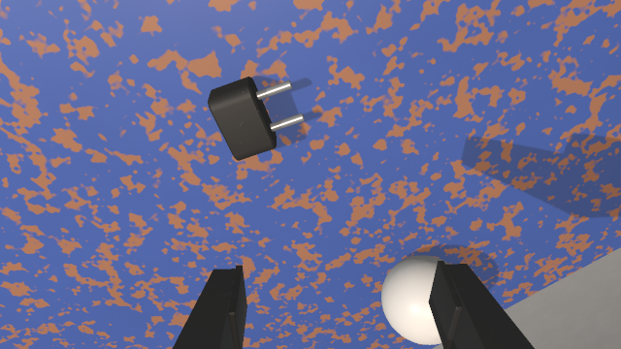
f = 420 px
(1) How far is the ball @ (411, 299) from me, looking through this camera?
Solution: 255 mm
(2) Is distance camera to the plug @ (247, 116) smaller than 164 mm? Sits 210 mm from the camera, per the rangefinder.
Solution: no
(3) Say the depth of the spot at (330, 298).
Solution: 317 mm
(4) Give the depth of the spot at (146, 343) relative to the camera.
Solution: 327 mm
